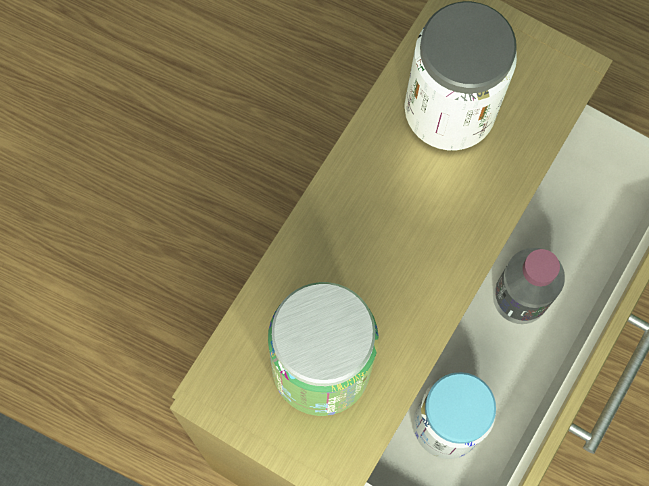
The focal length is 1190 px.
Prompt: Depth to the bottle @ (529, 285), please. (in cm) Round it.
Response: around 103 centimetres

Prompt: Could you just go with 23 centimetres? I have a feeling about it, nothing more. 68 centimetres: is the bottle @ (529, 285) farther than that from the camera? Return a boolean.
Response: true

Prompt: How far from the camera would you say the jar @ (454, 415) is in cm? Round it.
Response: around 98 centimetres

